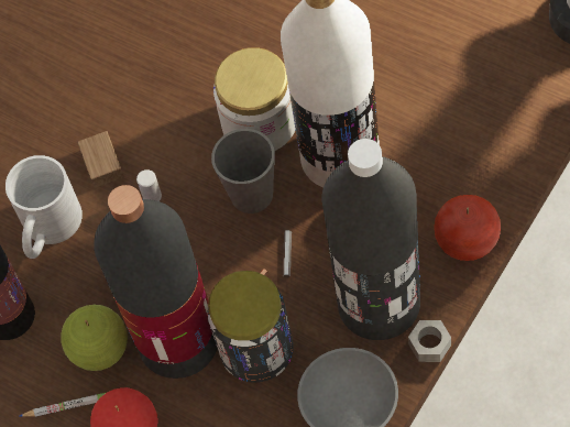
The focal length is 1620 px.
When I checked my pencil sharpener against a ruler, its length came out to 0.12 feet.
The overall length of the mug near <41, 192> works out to 0.3 feet.
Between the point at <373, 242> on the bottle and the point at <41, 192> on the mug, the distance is 1.6 feet.
